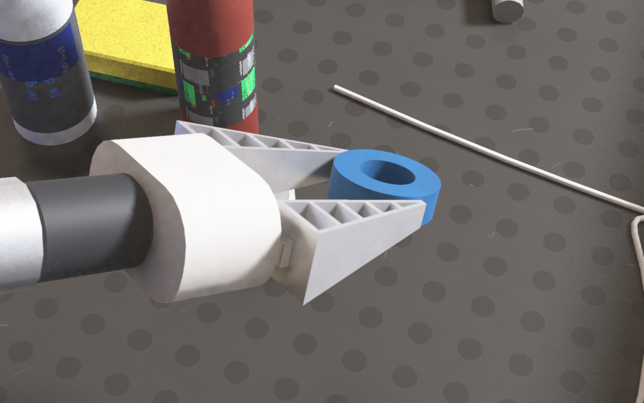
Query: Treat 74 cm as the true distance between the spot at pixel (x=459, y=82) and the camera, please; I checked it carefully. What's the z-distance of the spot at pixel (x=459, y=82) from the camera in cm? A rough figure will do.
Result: 74 cm.
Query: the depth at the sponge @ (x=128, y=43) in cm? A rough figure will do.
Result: Roughly 72 cm.
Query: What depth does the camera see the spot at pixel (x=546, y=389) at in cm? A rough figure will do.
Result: Roughly 60 cm.
